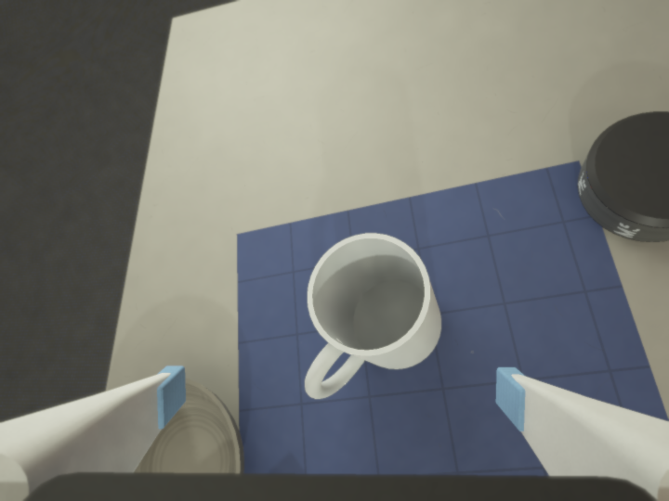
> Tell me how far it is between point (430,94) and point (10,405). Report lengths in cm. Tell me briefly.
About 176.2 centimetres, straight-line.
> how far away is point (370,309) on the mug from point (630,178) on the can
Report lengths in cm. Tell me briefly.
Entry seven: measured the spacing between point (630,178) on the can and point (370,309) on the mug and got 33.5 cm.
33.5 centimetres
